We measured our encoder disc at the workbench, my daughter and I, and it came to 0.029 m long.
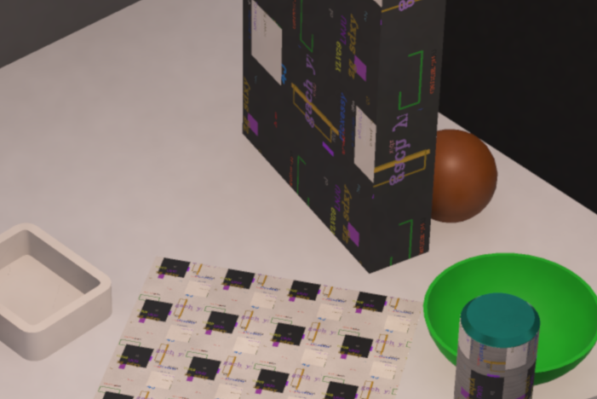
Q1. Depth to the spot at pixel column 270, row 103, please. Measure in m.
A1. About 1.9 m

